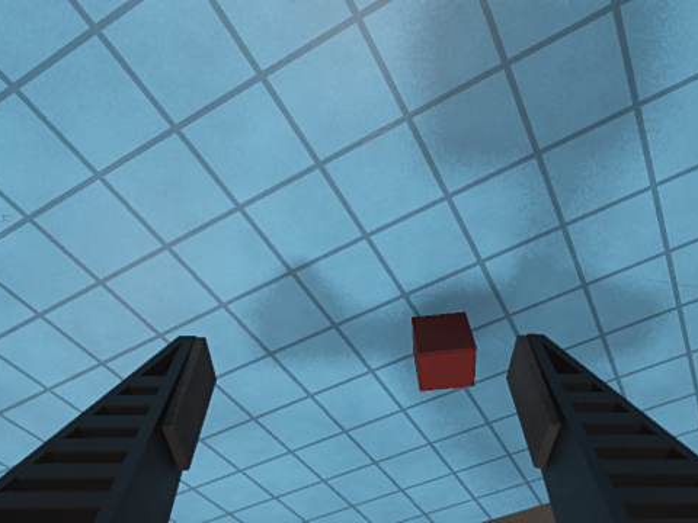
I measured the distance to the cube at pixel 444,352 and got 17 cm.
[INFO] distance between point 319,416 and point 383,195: 11 cm
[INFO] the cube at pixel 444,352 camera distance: 17 cm
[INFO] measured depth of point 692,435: 24 cm
